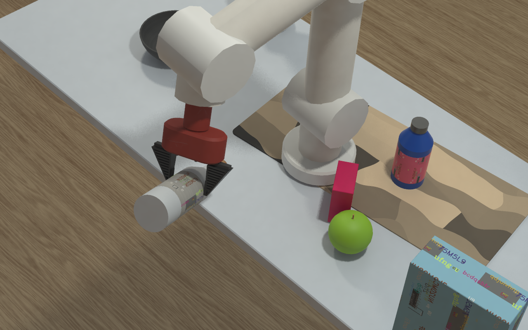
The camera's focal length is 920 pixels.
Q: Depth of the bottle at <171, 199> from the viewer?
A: 4.5 feet
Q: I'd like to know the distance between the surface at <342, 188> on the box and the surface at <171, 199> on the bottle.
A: 1 foot
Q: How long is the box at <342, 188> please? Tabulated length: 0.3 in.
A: That 0.3 in doesn't fit this picture. I'd estimate 0.3 feet.
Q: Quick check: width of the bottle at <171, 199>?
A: 0.2 feet
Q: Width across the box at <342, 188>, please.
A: 0.1 feet
